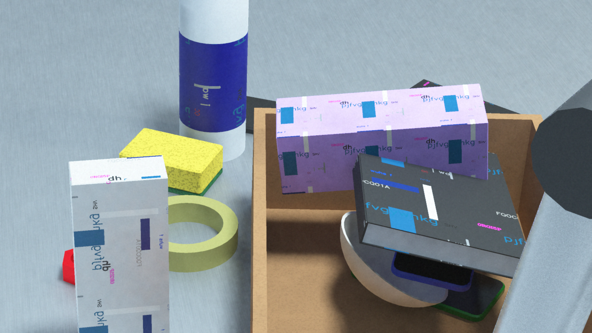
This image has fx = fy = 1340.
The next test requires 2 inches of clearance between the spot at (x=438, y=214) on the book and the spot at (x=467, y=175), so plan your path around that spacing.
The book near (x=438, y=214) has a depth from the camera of 47.7 inches.
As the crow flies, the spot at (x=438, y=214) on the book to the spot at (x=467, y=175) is 4.3 inches.
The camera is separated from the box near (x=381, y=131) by 50.2 inches.
